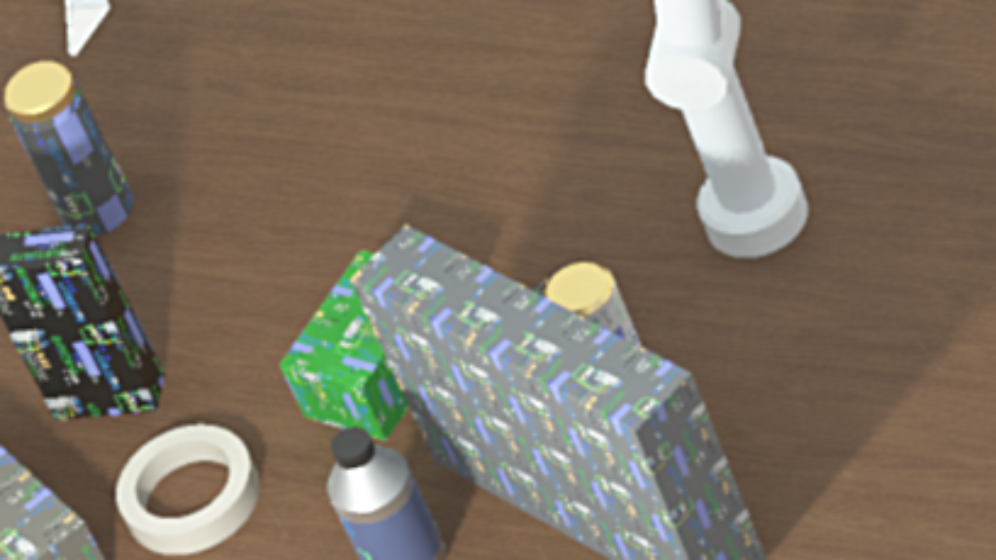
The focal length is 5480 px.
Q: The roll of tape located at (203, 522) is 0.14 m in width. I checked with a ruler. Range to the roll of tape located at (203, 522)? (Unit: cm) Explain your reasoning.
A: Actual span = 14.0 cm (your figure)
Endpoints: (128, 520), (250, 459)
Span in the image = sqrt((250 - 128)^2 + (520 - 459)^2) = 136 px
Distance = focal length * actual span / span in the image = 5480 * 14.0 / 136 = 564.1 cm
